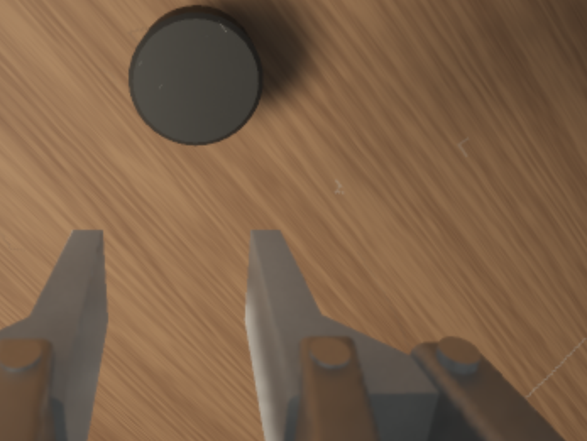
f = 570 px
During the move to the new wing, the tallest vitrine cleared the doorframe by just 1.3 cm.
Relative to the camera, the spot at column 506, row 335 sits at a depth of 22 cm.
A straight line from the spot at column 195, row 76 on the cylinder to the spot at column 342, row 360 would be 9.5 cm long.
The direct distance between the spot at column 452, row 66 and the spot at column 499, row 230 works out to 5.9 cm.
